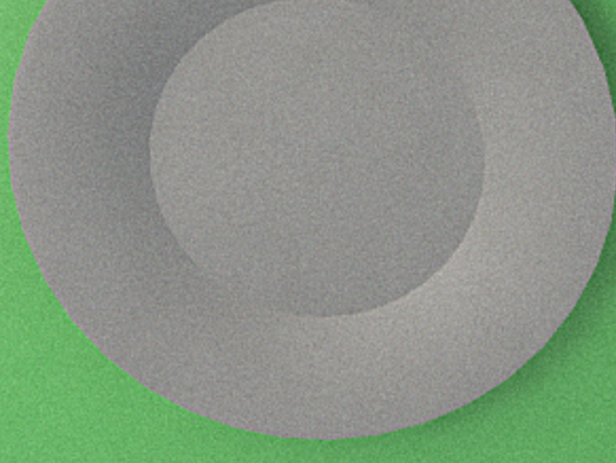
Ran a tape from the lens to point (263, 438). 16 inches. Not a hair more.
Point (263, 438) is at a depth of 16 inches.
